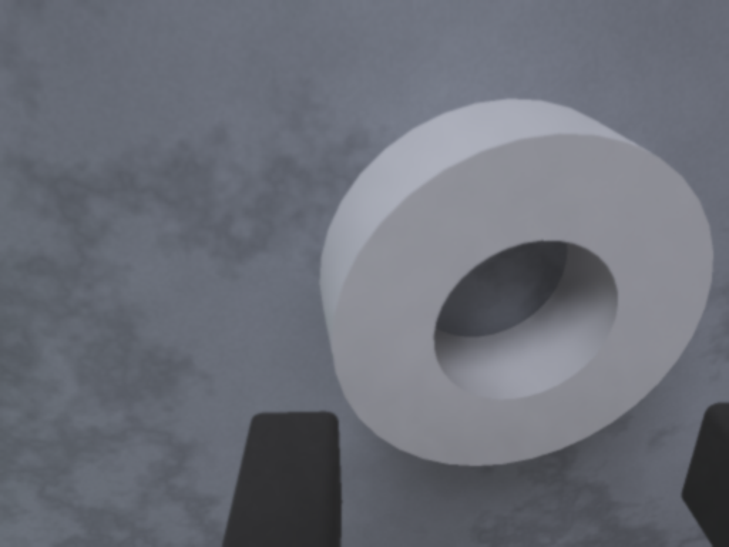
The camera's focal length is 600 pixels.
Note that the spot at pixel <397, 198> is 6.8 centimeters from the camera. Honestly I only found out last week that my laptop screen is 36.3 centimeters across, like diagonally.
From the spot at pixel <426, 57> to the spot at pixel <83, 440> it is 7.7 centimeters.
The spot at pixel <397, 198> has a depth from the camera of 6.8 centimeters.
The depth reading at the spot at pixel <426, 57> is 7.4 centimeters.
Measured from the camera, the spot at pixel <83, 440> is 9.5 centimeters away.
